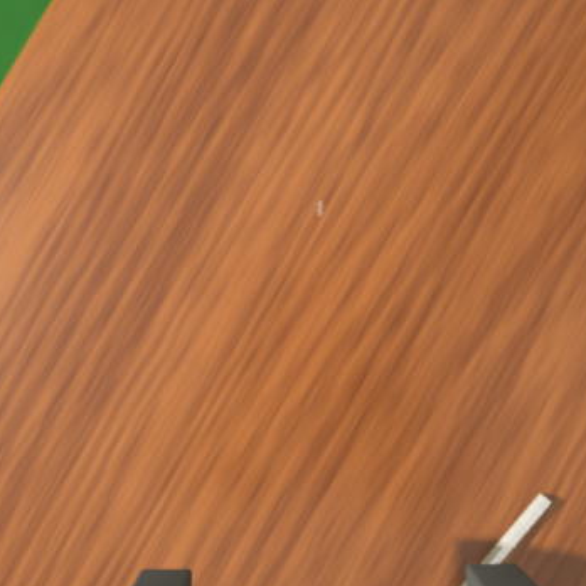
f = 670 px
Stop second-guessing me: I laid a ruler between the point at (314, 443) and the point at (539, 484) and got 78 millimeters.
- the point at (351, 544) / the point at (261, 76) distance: 166 millimeters
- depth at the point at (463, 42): 234 millimeters
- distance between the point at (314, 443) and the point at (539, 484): 78 millimeters
